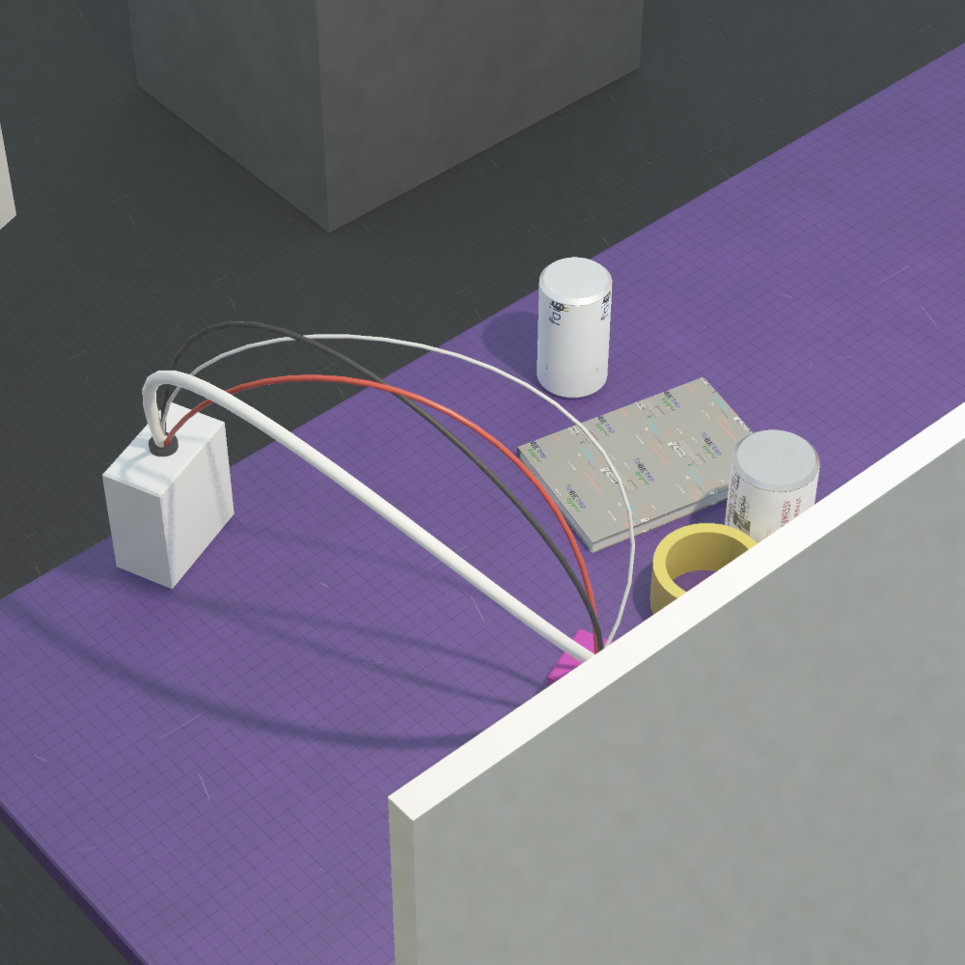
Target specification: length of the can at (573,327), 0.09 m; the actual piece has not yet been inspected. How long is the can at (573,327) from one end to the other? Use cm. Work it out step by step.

Distance from the camera ≈ 218.1 cm
Edge pixels: (572, 398), (576, 258)
Size in the image = sqrt((576 - 572)^2 + (398 - 258)^2) = 140 px
Focal length ≈ 2370 px
True size = distance from the camera * size in the image / focal length = 218.1 * 140 / 2370 = 12.9 cm
